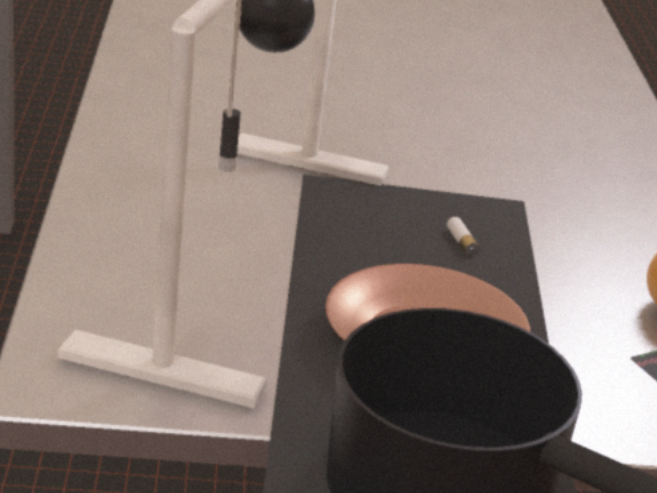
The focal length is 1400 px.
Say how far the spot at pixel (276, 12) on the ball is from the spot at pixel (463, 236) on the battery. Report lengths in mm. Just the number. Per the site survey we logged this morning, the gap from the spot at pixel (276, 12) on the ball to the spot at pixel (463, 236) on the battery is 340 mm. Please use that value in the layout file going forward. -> 340
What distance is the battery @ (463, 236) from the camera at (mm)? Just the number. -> 1494
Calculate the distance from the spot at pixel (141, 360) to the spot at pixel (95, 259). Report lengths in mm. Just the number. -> 201
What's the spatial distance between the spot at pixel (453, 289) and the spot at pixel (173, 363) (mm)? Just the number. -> 310
